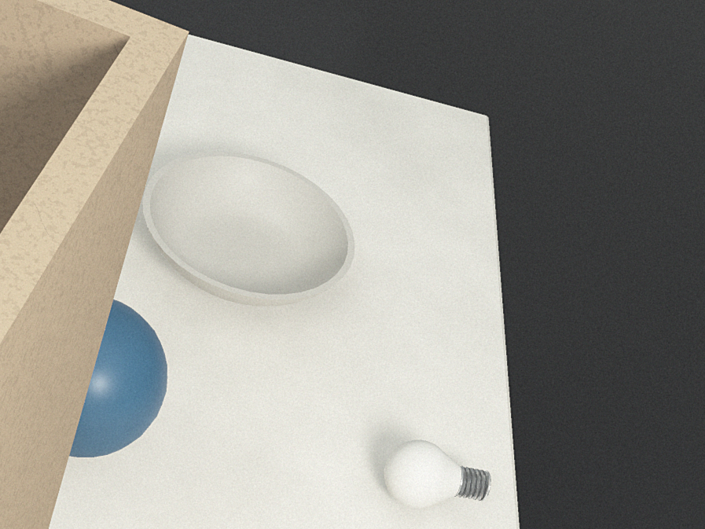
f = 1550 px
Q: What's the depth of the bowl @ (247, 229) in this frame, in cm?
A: 66.5 cm
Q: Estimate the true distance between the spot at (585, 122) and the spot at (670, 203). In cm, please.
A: 18.1 cm
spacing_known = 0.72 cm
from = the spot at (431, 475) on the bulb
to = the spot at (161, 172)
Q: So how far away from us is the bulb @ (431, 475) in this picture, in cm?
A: 56.5 cm
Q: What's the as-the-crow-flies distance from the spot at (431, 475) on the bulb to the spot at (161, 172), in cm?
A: That 0.72 cm doesn't fit this picture. I'd estimate 17.8 cm.
